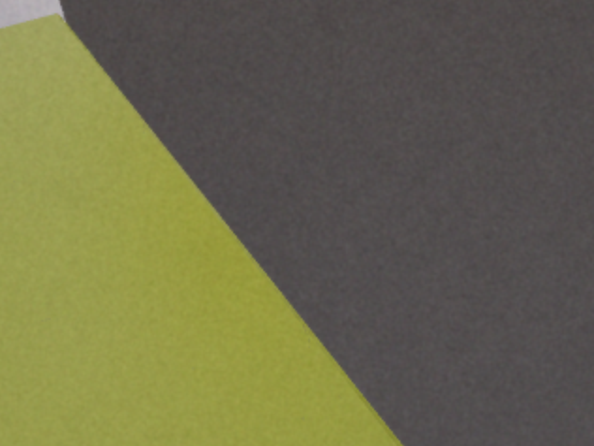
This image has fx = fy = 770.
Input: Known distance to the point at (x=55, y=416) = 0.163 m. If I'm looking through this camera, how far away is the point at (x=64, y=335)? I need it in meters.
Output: 0.182 m
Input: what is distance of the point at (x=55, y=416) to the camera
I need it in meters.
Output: 0.163 m
